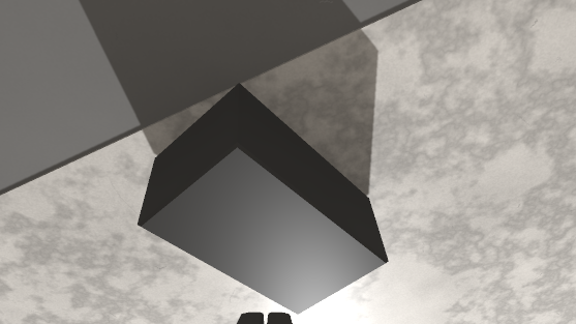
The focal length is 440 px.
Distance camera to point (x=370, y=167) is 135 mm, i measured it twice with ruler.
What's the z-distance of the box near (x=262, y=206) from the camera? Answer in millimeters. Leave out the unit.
104
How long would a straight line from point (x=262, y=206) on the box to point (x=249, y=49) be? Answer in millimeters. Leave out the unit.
39
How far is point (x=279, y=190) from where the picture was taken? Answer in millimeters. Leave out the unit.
102
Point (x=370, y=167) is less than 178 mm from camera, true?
yes
